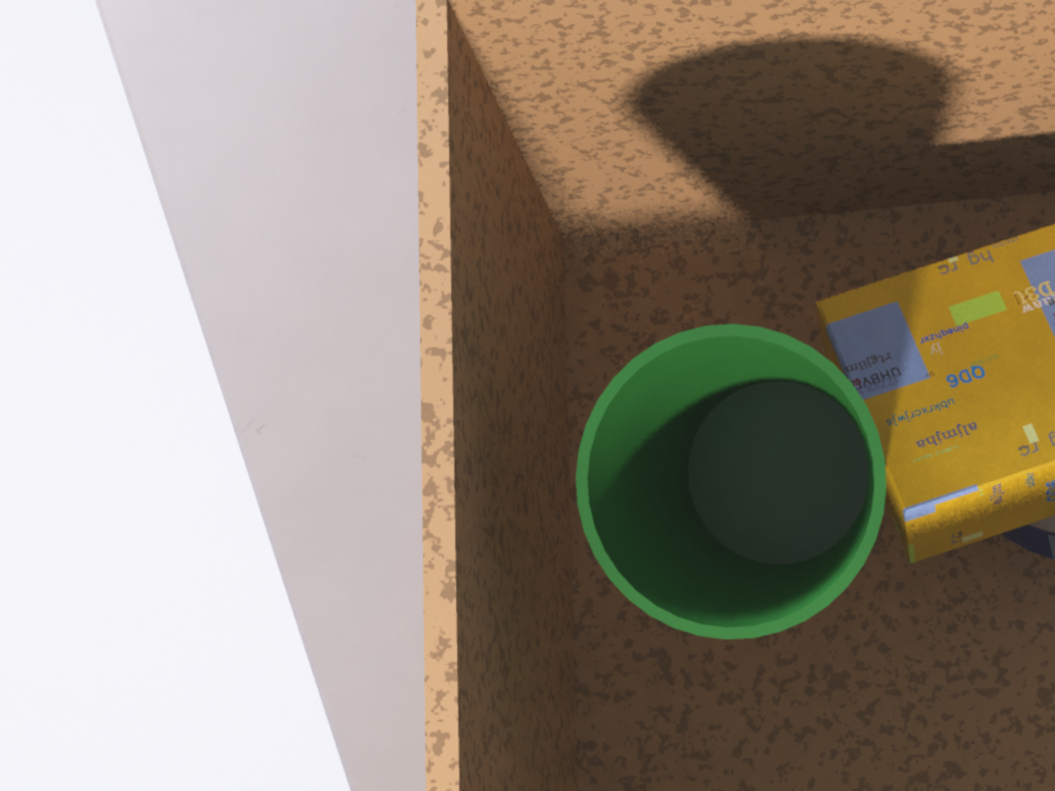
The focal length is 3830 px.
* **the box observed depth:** 104.2 cm
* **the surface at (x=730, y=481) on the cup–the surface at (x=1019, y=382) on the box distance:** 8.3 cm
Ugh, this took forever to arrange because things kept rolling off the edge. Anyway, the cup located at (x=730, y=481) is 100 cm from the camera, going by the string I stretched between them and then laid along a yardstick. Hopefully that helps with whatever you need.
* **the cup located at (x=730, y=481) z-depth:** 100 cm
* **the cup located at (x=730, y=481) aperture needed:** 7.6 cm
